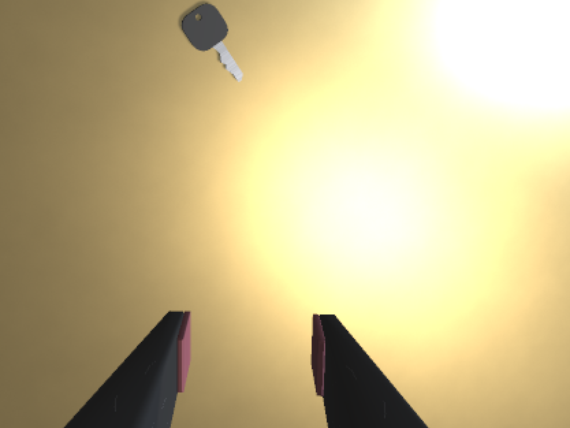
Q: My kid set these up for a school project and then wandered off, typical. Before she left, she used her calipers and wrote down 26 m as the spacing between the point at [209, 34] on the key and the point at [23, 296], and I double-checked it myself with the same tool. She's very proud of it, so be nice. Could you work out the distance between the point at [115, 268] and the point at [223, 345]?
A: approx 0.1 m
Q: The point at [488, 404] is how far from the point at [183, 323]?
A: 0.482 m or so.
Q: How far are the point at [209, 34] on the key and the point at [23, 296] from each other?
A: 26 m can't be right. It looks like about 0.206 m.
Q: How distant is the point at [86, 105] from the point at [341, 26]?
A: Roughly 0.172 m in a straight line.
